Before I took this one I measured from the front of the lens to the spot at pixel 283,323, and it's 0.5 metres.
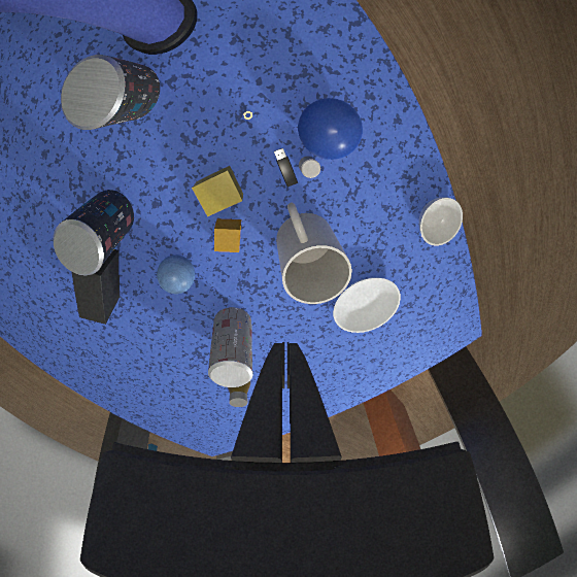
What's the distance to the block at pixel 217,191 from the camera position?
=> approximately 0.314 metres
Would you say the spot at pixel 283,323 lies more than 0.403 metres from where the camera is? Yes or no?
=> yes
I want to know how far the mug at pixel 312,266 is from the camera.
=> approximately 0.413 metres
